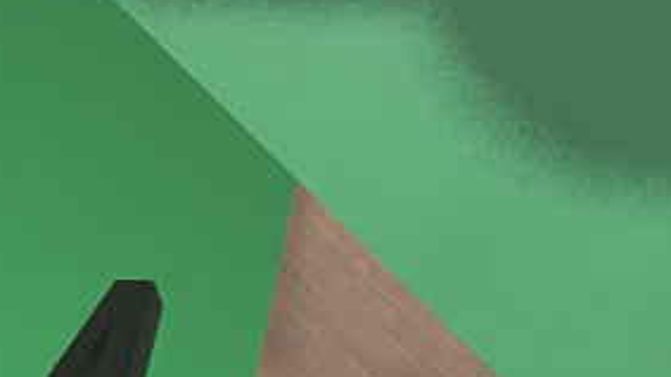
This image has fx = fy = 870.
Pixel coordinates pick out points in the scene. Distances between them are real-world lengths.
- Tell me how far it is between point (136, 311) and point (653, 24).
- Roughly 11.9 centimeters.
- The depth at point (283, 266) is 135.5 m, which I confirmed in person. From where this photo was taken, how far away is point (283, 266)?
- It looks closer to 135.5 centimeters, so I'd double-check that 135.5 m.
